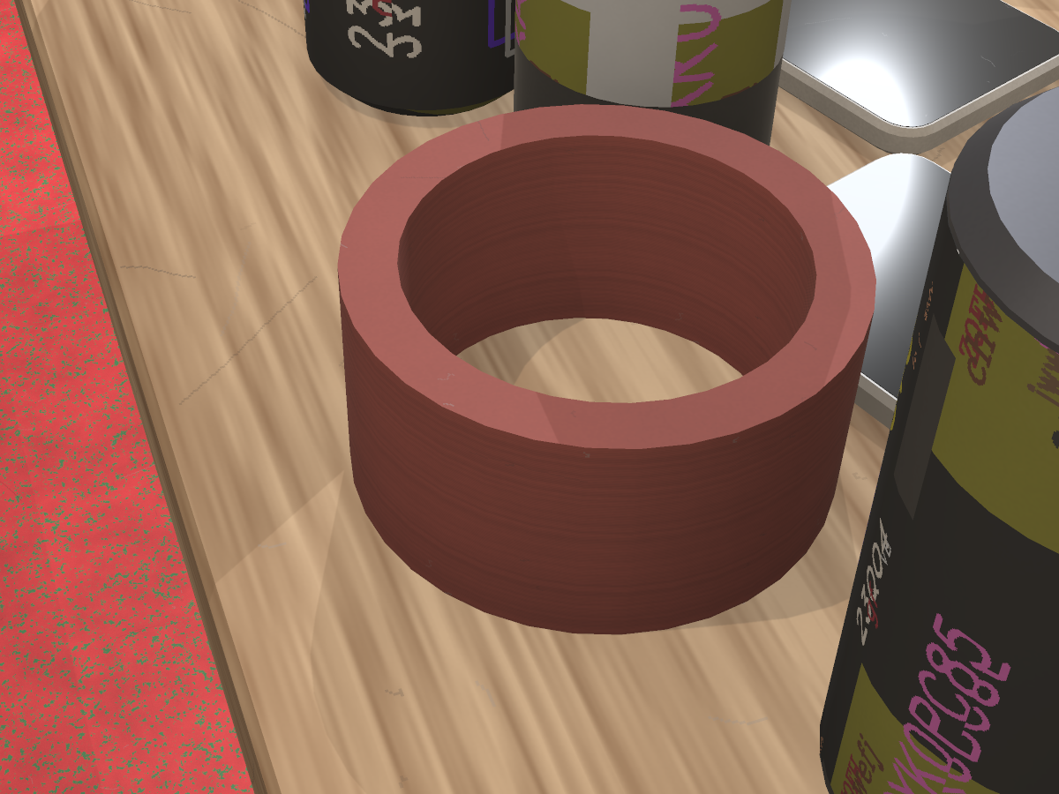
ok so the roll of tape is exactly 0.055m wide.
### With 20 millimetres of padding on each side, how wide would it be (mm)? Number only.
95

